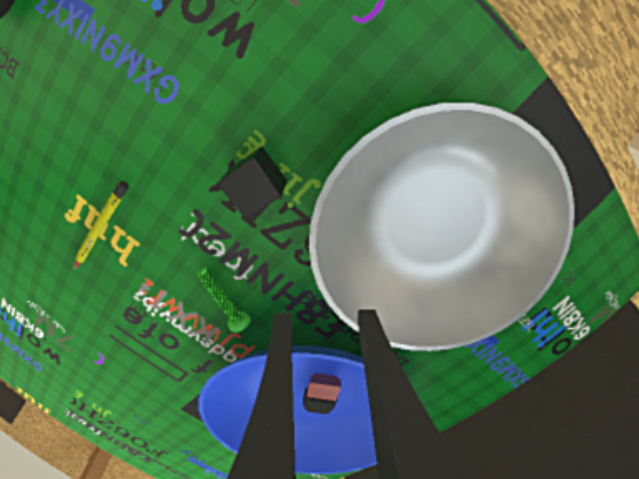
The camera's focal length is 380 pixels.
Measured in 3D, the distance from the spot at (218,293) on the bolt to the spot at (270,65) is 14 cm.
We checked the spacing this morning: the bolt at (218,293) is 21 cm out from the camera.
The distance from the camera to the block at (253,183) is 16 cm.
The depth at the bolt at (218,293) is 21 cm.
